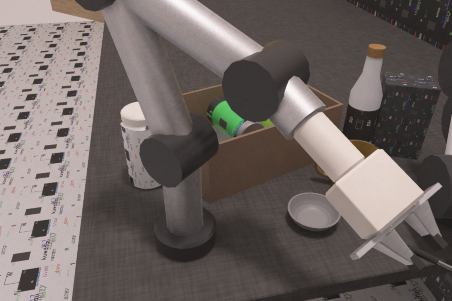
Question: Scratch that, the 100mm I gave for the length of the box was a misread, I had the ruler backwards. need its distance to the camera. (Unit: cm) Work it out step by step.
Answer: Physical size ≈ 17.0 cm
Edge pixels: (399, 157), (413, 74)
Apparent size = sqrt((413 - 399)^2 + (157 - 74)^2) = 84 px
Focal length ≈ 390 px
Distance = focal length * physical size / apparent size = 390 * 17.0 / 84 = 78.9 cm
